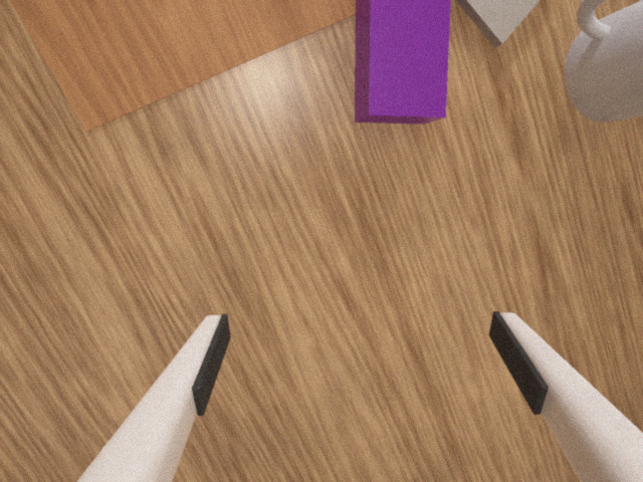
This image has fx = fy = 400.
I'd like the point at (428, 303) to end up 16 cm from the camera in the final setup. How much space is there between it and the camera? 30.8 cm
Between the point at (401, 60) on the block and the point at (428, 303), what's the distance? 17.6 cm
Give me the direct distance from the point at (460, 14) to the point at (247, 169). 18.6 cm
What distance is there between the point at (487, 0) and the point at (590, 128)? 13.2 cm
